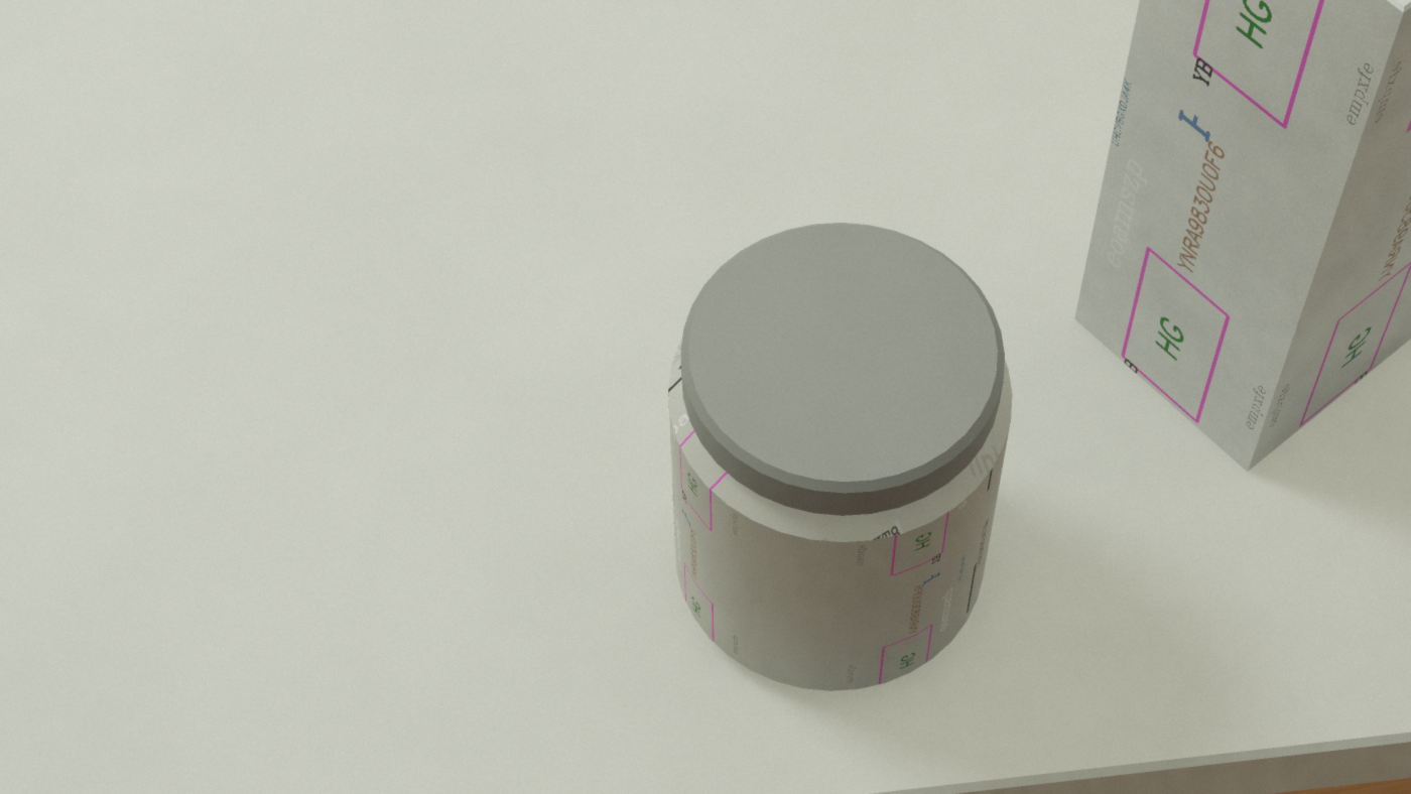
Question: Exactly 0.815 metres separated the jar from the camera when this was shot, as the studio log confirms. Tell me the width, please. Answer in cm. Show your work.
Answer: Depth ≈ 81.5 cm (given)
Edges: (671, 456), (1004, 456)
Size in pixels = 1004 - 671 = 333 px
Focal length ≈ 2480 px
Physical size = depth * size in pixels / focal length = 81.5 * 333 / 2480 = 10.9 cm
